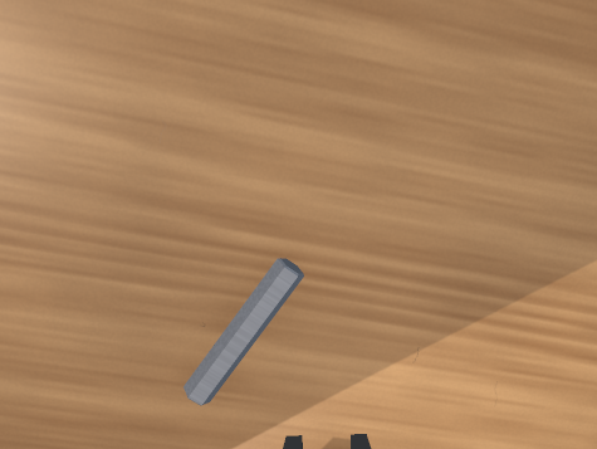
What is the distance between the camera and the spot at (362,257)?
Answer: around 15 cm
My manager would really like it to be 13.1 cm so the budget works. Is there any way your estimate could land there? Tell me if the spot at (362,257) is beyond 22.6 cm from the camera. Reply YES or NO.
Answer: NO
